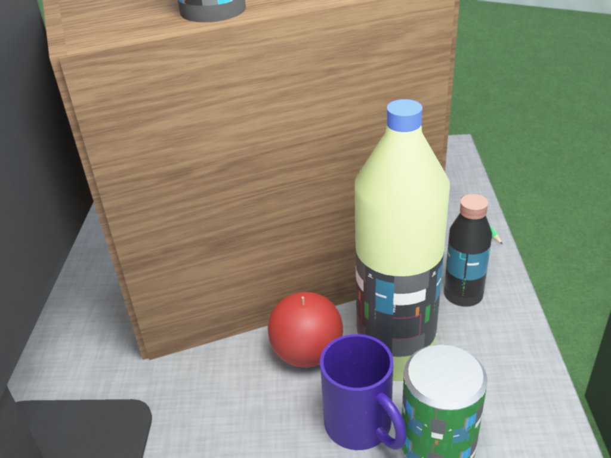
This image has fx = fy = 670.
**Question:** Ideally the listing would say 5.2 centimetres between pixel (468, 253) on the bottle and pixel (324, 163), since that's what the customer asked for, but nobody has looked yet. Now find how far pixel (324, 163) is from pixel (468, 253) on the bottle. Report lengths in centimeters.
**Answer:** 20.2

